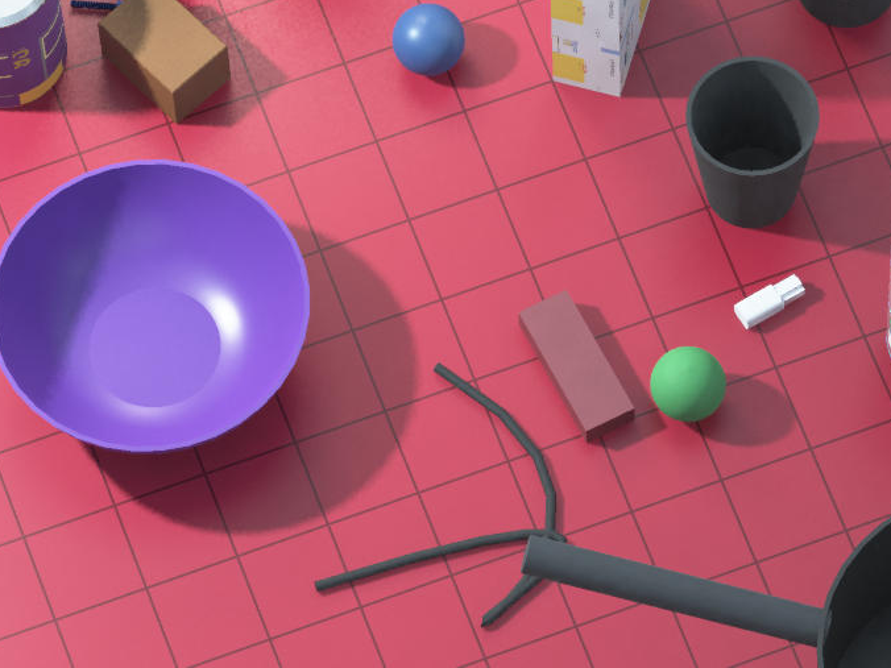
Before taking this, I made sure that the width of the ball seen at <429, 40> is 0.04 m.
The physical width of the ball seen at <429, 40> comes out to 0.04 m.
